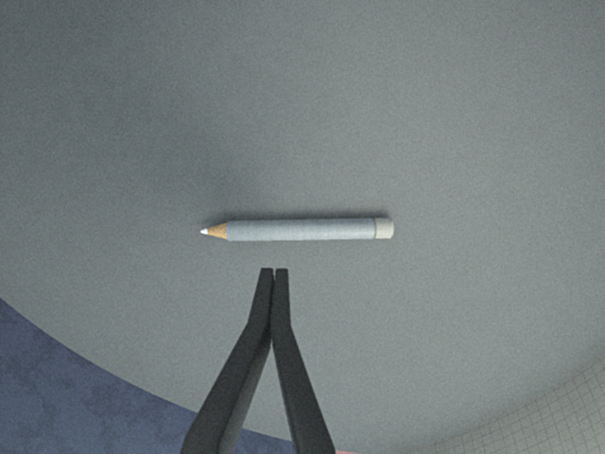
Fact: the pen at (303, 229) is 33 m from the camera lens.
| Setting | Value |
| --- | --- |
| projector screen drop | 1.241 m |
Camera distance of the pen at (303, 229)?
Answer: It looks closer to 0.149 m, so I'd double-check that 33 m.
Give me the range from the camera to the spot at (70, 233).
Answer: 0.168 m
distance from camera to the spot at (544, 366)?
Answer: 0.287 m
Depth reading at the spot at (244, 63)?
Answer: 0.112 m
